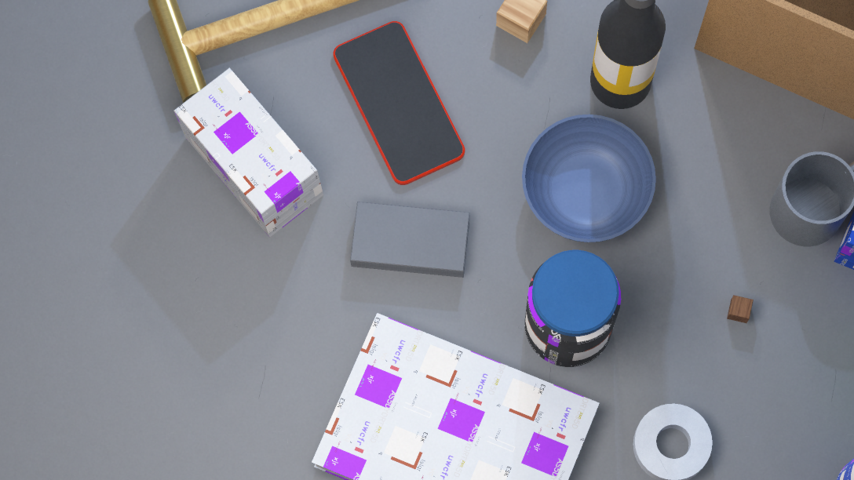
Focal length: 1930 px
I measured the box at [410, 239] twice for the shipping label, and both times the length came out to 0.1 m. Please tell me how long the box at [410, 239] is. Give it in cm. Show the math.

Real size: about 10.0 cm (from the question)
There's nothing to calculate: the length is 10.0 cm.
